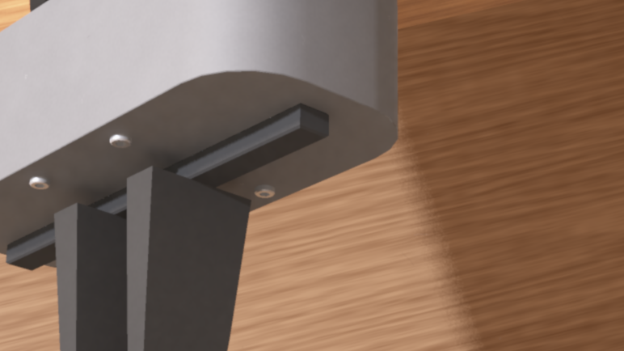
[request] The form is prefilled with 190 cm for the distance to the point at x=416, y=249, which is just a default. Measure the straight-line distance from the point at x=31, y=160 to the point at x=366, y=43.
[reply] ~8.8 cm
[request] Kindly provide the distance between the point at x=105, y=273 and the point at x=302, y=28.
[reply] ~8.6 cm
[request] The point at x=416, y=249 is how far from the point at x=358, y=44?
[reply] ~126.6 cm
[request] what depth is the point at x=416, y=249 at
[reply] ~163 cm
